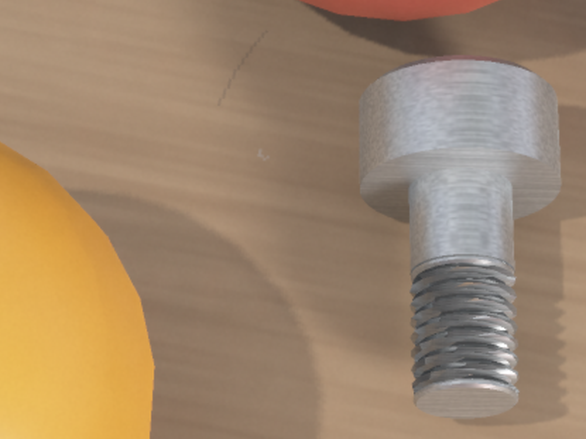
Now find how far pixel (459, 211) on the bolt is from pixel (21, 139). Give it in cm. approximately 7.2 cm
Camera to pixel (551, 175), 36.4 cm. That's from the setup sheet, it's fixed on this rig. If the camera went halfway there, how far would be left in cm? 18.2 cm
